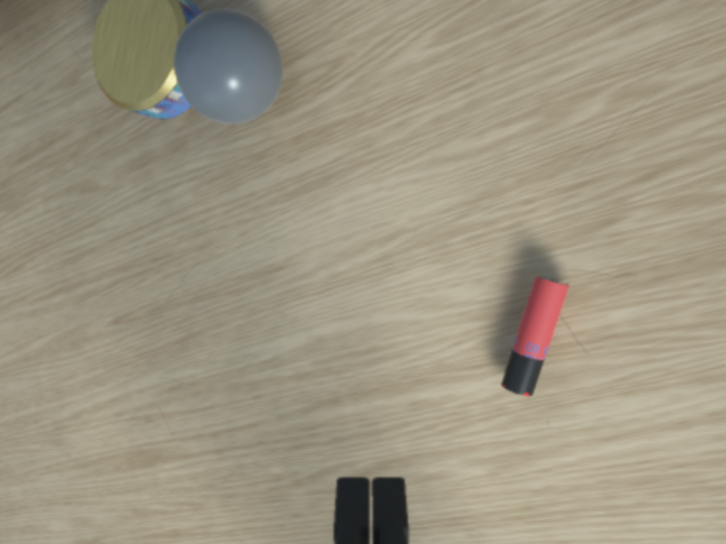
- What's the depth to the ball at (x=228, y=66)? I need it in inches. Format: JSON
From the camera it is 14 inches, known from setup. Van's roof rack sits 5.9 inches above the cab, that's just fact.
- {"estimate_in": 14}
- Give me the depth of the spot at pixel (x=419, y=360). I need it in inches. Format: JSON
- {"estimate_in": 14.8}
